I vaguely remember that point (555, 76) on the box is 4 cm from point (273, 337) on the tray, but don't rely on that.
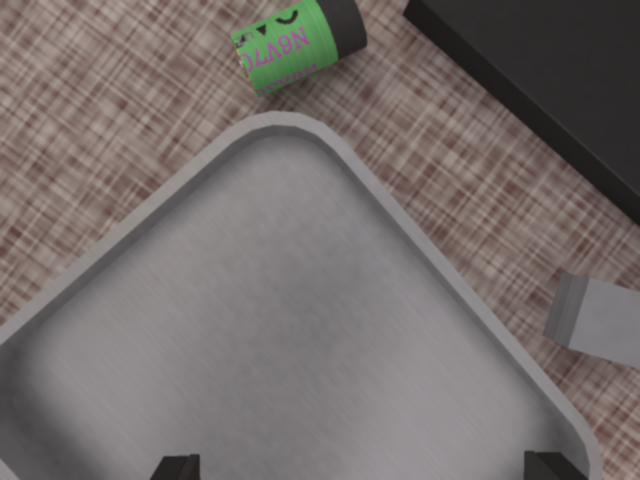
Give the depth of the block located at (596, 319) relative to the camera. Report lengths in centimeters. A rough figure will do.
28 cm
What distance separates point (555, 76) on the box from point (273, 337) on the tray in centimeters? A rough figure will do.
19 cm
